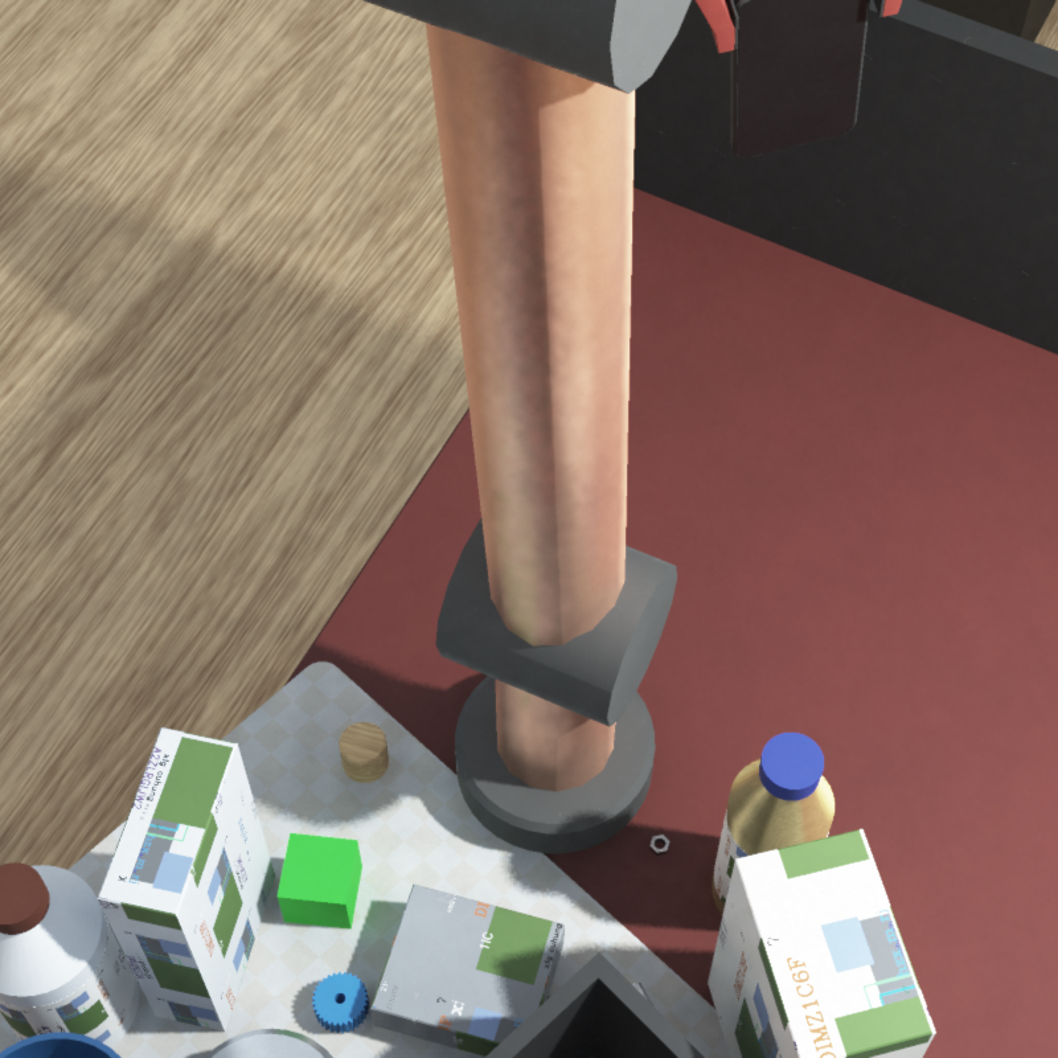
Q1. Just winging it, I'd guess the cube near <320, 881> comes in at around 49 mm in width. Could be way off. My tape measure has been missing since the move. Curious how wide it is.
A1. roughly 40 mm

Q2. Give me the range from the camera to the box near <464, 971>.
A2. 1012 mm from the camera.

